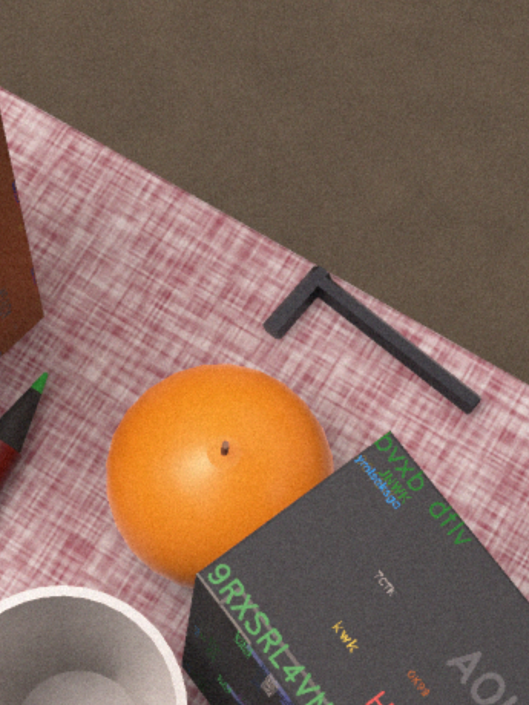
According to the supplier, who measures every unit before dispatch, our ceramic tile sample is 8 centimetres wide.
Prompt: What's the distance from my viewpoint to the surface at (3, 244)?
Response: about 48.8 centimetres

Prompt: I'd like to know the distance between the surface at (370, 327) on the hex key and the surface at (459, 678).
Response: about 24.7 centimetres

